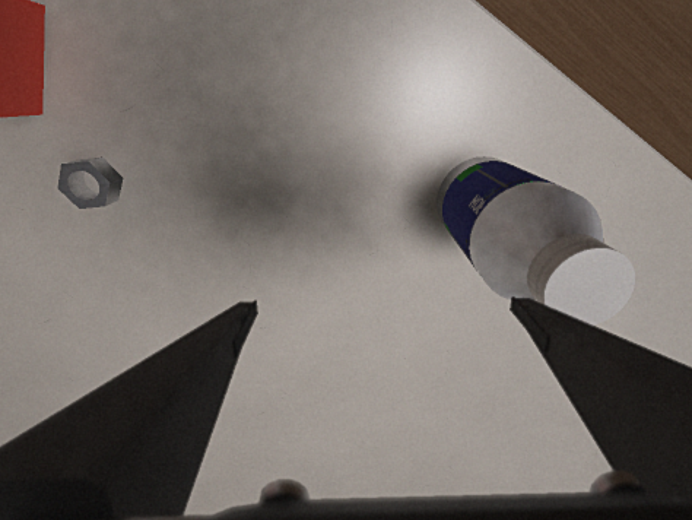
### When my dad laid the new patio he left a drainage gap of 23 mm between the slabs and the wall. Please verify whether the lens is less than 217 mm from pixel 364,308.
No

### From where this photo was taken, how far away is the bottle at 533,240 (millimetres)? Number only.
133

